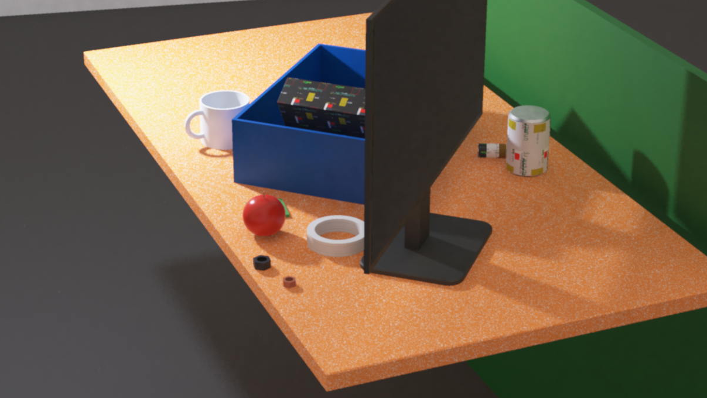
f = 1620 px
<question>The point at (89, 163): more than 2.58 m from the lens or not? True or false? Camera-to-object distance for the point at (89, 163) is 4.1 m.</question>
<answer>True</answer>
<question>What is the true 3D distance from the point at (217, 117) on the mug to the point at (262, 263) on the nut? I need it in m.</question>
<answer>0.42</answer>
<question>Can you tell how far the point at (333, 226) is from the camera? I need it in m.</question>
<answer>2.34</answer>
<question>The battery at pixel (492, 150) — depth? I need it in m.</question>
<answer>2.57</answer>
